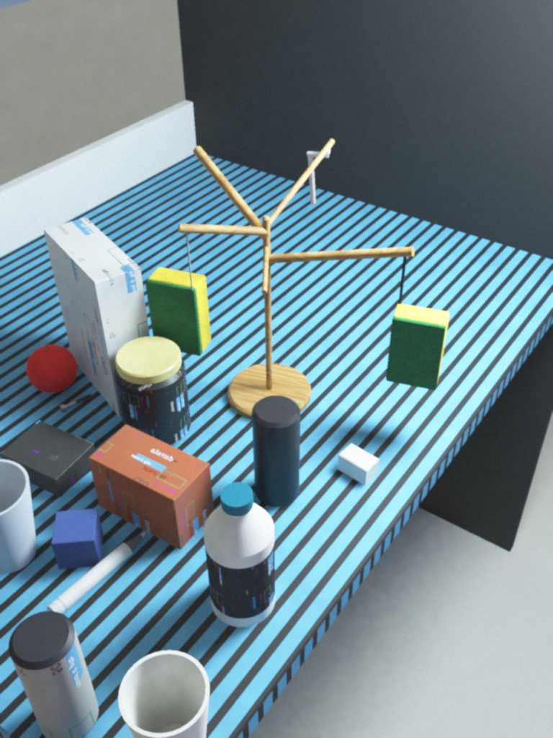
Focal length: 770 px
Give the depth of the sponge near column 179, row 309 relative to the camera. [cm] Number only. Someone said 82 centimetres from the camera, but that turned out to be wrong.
94
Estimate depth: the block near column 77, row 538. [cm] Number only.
82
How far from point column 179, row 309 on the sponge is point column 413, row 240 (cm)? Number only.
59
